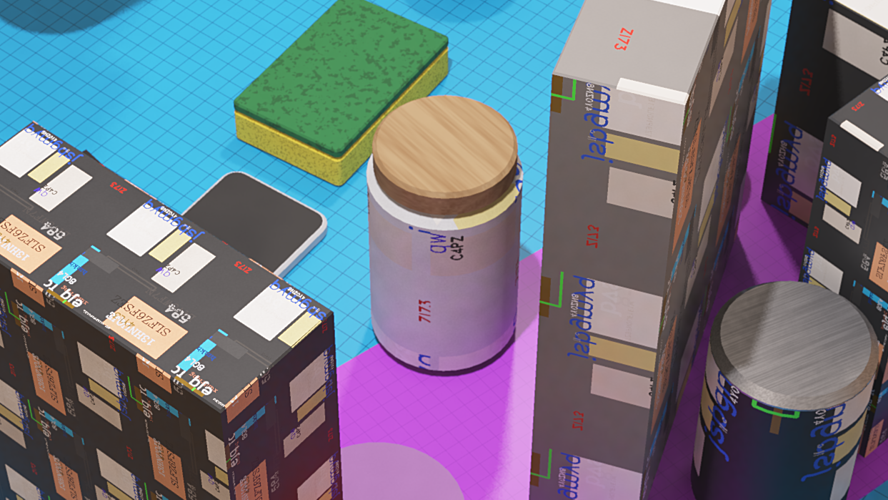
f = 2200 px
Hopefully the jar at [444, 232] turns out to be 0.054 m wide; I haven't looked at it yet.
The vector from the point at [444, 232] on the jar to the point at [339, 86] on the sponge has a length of 0.206 m.
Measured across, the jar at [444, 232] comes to 0.072 m.
